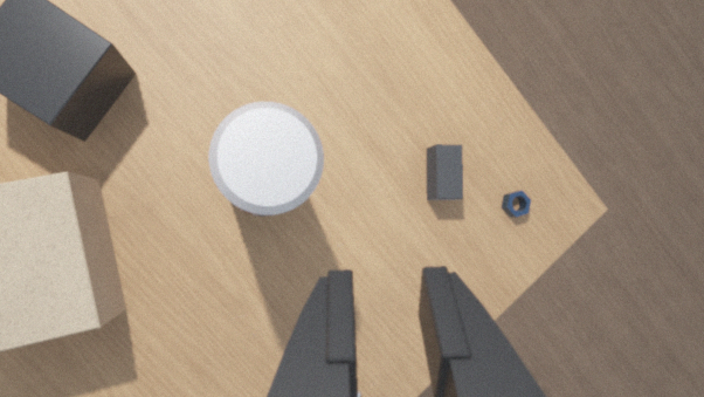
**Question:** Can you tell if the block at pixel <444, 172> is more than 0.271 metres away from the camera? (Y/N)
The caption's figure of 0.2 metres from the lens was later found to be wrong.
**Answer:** Y

